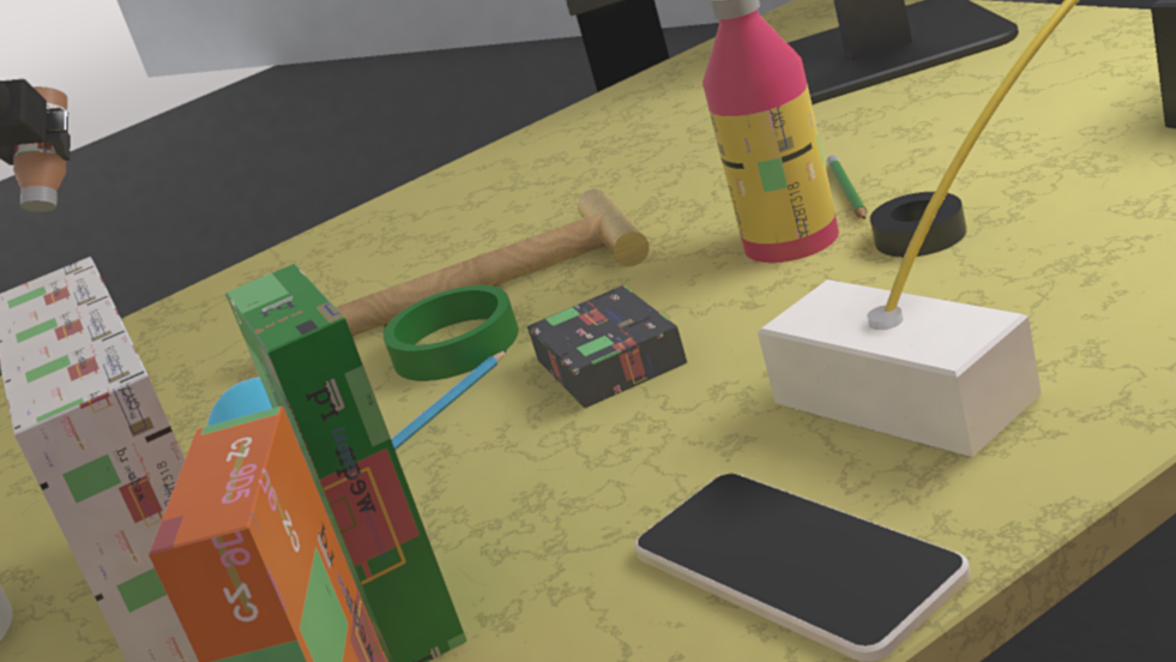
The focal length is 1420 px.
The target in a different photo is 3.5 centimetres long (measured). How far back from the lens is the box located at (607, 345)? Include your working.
True span ≈ 8.1 cm
Endpoints: (548, 370), (668, 319)
Apparent span = sqrt((668 - 548)^2 + (370 - 319)^2) = 130 px
Distance from the camera = focal length * true span / apparent span = 1420 * 8.1 / 130 = 88.5 cm
